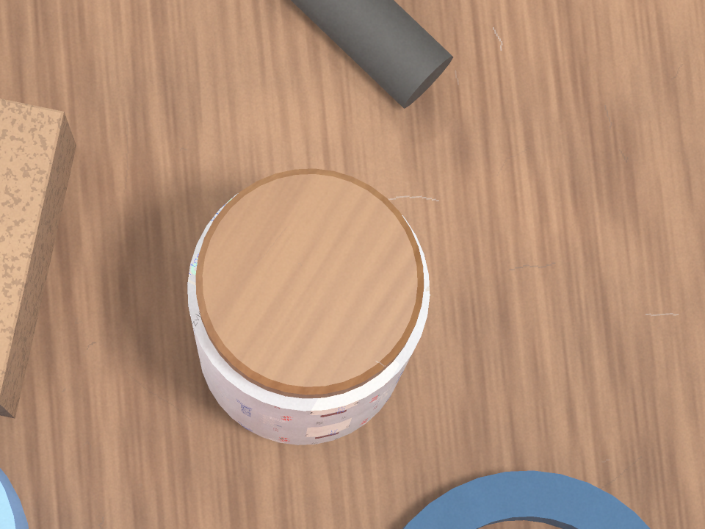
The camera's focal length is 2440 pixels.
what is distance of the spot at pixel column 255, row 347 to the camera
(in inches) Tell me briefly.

27.1 inches, roughly.

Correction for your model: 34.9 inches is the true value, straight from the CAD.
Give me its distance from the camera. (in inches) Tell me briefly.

Based on your figure, 34.9 inches.

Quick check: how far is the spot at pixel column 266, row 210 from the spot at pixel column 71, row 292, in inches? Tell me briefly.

Straight line: 8.1 inches.

